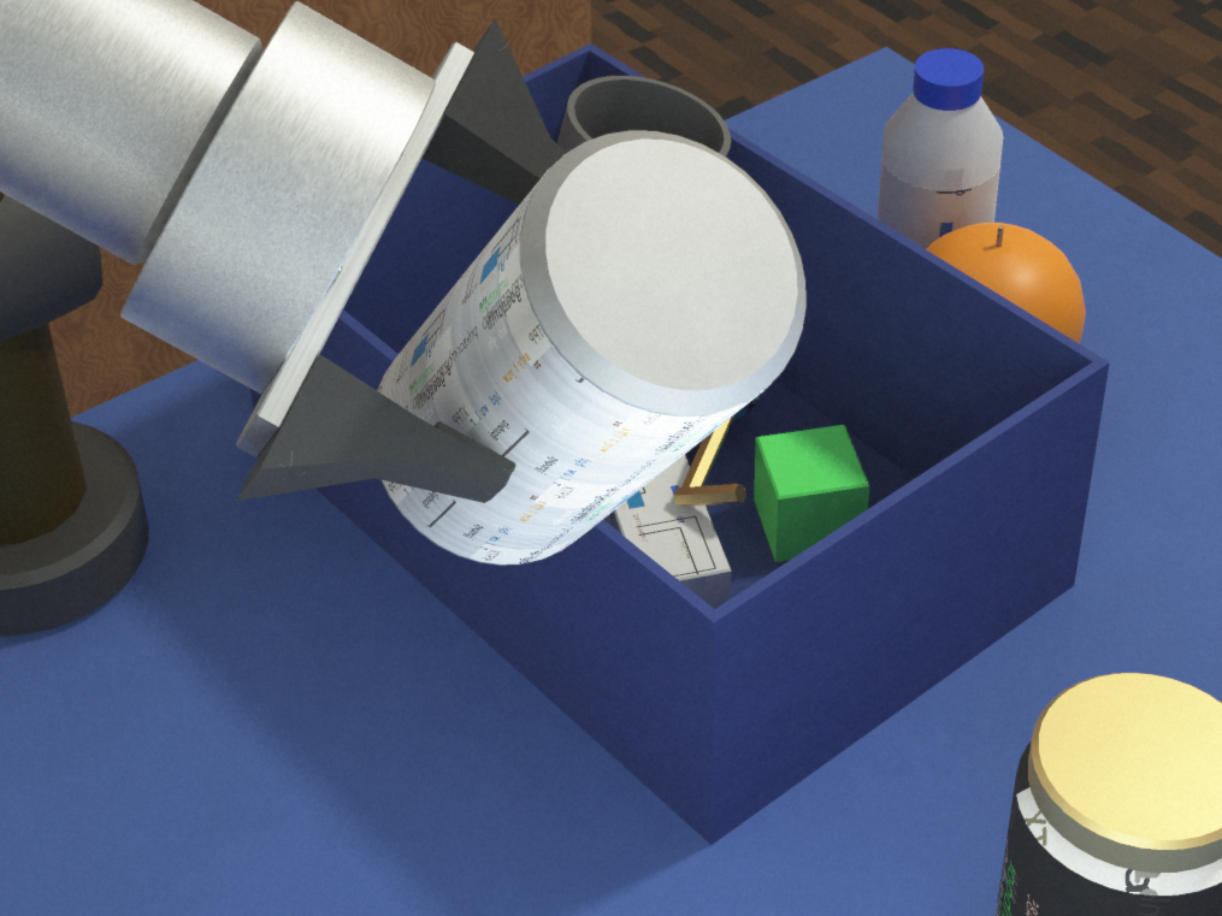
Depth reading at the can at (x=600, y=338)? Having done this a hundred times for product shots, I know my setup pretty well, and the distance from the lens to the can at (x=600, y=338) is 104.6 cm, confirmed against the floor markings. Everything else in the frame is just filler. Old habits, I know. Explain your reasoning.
Depth = 104.6 cm (from the question)
No estimate is needed, so the answer is 104.6 cm.
